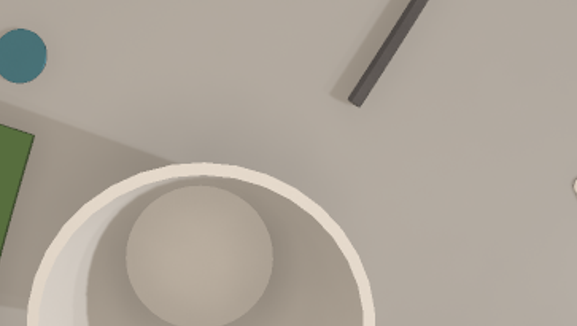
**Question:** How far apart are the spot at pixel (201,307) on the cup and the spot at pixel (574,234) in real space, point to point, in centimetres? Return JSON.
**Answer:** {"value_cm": 16.3}

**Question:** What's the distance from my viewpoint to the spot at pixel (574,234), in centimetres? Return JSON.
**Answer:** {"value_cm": 28.2}

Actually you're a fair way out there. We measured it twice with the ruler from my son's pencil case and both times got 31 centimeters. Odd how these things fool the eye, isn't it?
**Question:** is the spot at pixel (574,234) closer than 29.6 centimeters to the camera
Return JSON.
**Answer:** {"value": false}

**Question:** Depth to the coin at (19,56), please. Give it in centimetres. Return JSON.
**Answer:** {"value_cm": 26.8}

